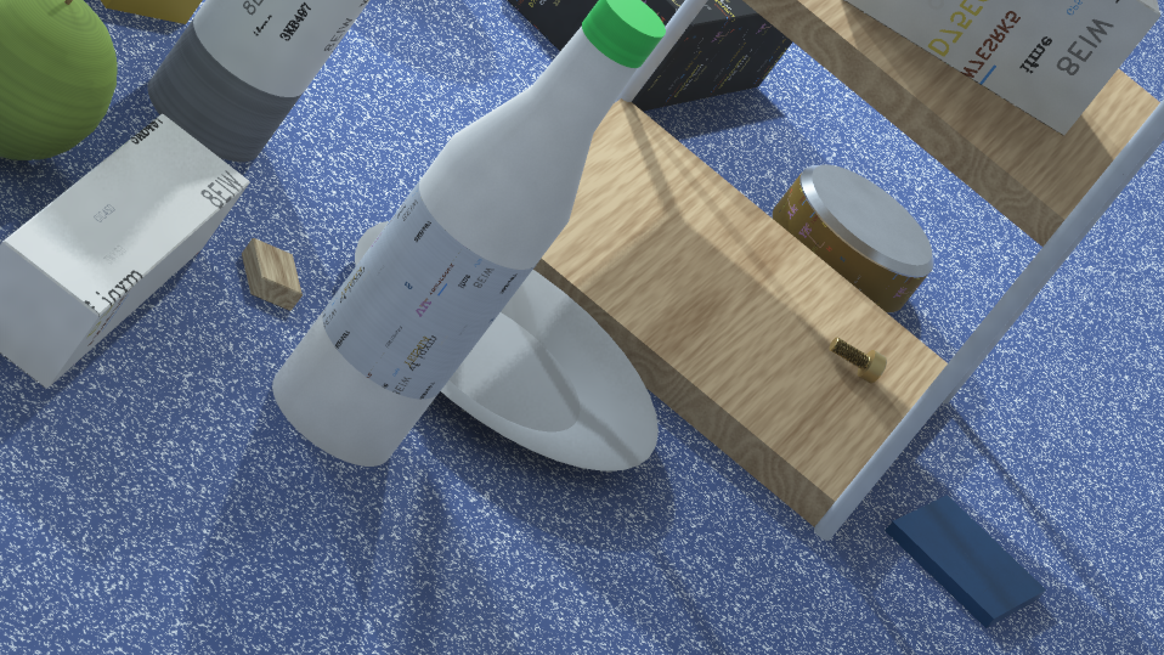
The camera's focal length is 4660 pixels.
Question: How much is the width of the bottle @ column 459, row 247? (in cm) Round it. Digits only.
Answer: 6

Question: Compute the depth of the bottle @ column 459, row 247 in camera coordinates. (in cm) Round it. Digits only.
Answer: 192

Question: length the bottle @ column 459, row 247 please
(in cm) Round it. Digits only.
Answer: 24

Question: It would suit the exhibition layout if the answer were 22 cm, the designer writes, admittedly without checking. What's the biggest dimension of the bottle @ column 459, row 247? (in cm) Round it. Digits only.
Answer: 24

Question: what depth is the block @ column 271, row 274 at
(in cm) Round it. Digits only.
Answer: 203

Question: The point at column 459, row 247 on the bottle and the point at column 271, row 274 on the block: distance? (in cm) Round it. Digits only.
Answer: 15

